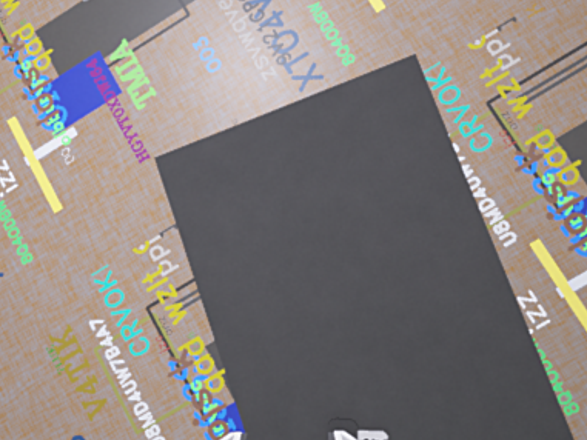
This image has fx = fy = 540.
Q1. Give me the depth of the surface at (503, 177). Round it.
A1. The depth is 43 centimeters.

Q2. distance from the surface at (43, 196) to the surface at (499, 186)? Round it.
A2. Close to 40 centimeters.

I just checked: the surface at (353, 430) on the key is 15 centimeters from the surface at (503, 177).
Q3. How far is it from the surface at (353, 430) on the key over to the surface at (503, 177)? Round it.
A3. 15 centimeters, going by the figure you gave.

